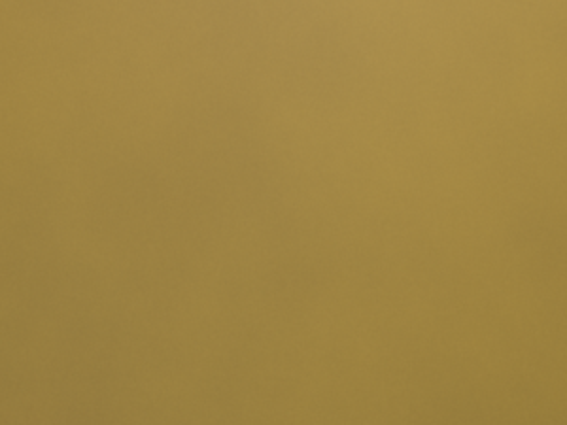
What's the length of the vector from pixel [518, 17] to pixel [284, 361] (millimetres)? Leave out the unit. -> 94
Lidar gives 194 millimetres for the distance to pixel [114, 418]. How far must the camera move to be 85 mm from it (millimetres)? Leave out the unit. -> 109
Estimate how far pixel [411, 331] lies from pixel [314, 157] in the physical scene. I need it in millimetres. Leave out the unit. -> 46
